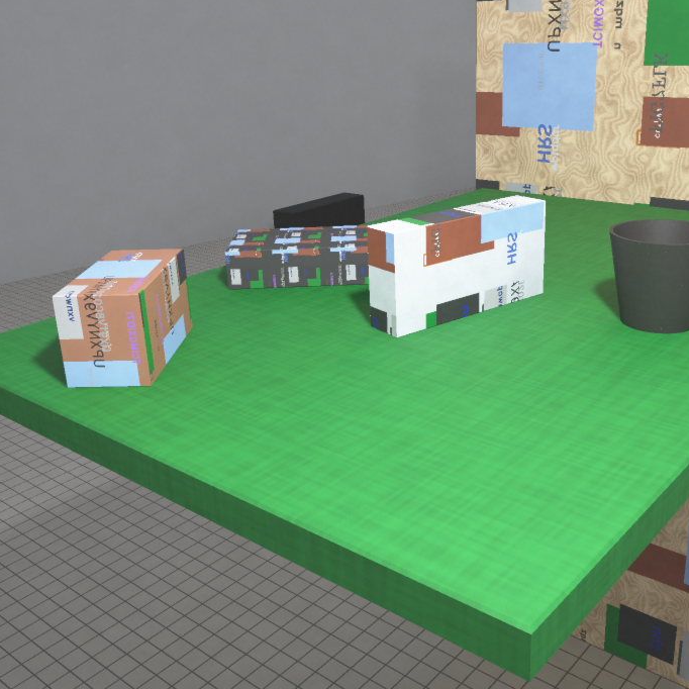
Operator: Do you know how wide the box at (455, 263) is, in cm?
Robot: 9.6 centimeters.
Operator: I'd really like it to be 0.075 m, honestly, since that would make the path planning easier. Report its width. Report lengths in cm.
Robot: 9.6 centimeters.
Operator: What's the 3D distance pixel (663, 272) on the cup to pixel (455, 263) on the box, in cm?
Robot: 17.1 centimeters.
